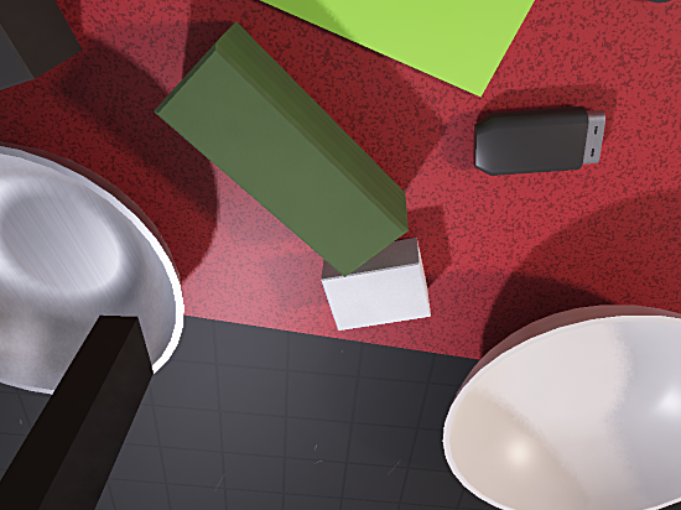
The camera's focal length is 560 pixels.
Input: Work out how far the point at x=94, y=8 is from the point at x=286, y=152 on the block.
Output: Approximately 86 mm
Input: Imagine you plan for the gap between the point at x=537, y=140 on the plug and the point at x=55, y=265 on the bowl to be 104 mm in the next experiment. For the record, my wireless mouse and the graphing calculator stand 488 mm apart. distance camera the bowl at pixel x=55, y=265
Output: Approximately 257 mm
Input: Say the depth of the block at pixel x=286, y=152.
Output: Approximately 188 mm
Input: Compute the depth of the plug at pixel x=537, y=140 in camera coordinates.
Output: Approximately 202 mm
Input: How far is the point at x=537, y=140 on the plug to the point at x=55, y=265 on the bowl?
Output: Approximately 215 mm
